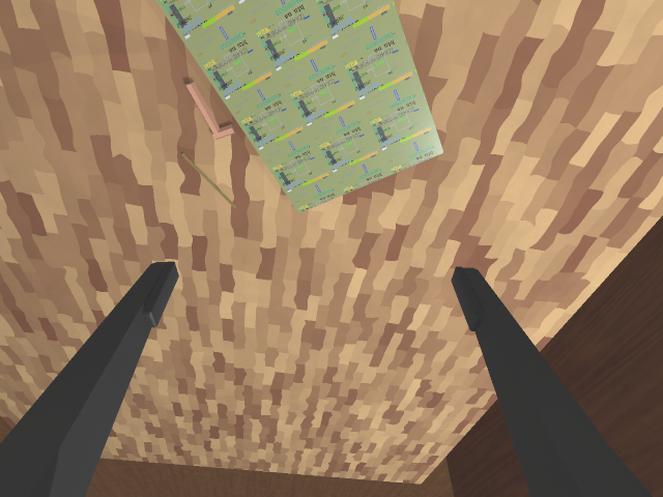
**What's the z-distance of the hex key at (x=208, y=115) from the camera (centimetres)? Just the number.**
35.4

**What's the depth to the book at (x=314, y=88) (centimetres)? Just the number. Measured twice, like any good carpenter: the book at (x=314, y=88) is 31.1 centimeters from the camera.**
31.1

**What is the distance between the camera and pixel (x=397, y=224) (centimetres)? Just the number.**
44.2

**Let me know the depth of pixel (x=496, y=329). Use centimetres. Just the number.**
10

